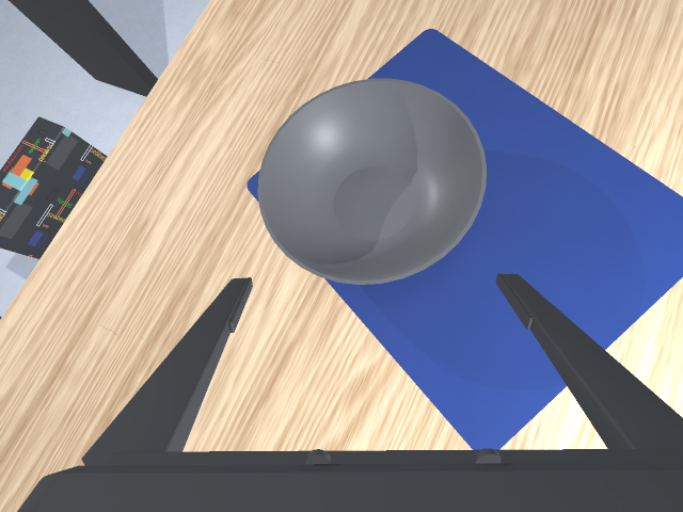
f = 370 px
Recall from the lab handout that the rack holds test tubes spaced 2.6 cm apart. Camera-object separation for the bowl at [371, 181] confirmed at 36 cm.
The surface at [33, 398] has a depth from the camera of 37 cm.
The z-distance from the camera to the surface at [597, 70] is 35 cm.
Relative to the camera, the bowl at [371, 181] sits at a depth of 36 cm.
